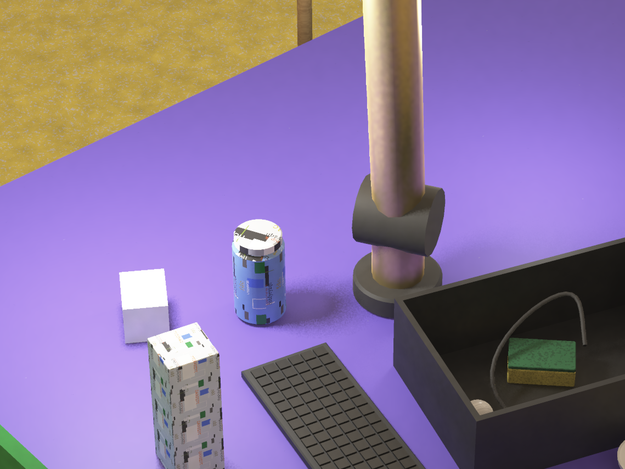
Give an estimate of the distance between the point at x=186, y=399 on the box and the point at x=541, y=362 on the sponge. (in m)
roughly 0.51 meters

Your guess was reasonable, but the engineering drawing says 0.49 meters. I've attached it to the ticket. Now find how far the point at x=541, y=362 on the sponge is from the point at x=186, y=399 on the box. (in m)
0.49 meters

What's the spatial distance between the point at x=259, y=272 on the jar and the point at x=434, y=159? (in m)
roughly 0.46 meters

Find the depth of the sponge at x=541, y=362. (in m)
roughly 2.77 meters

